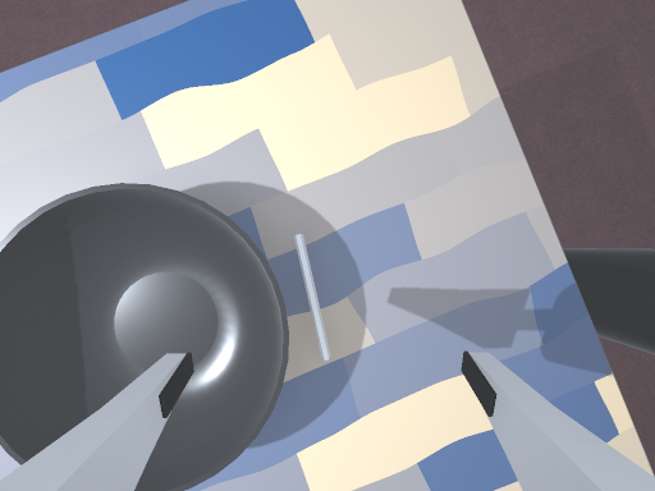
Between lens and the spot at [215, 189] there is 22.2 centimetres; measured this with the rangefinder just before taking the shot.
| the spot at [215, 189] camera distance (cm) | 22.2 |
